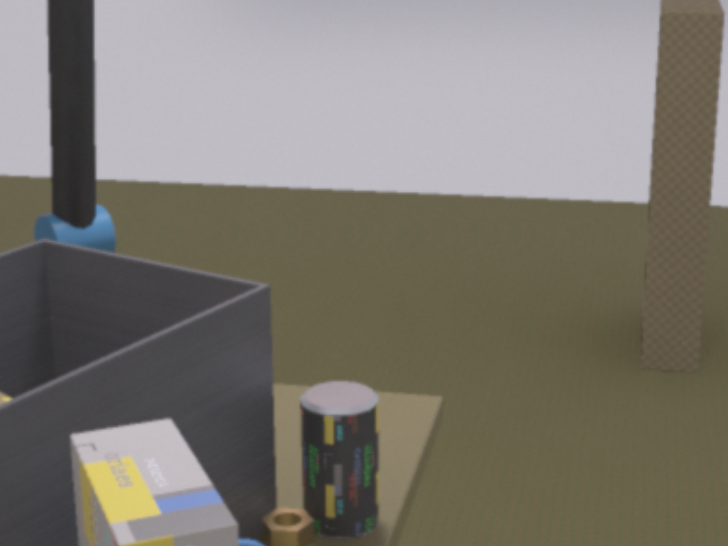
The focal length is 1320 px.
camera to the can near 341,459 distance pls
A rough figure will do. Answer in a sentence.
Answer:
It's roughly 110 cm from the lens.
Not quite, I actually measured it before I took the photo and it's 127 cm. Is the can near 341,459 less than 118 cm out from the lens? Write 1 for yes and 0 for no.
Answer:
0
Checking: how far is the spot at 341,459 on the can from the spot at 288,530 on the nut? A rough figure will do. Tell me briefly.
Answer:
Straight line: 9 cm.
